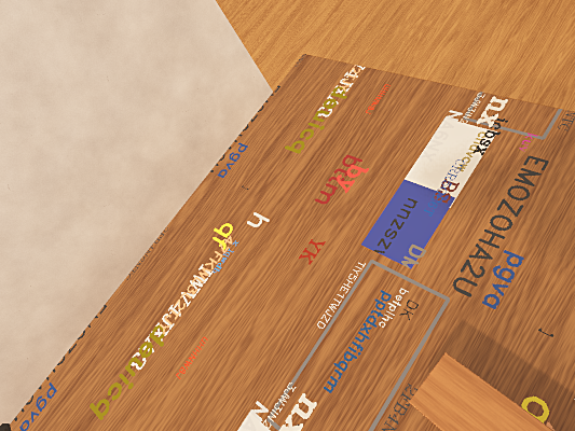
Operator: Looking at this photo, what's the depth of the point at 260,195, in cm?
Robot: 40.7 centimeters
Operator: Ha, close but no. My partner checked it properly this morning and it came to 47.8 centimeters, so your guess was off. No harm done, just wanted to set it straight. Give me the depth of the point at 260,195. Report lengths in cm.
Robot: 47.8 centimeters
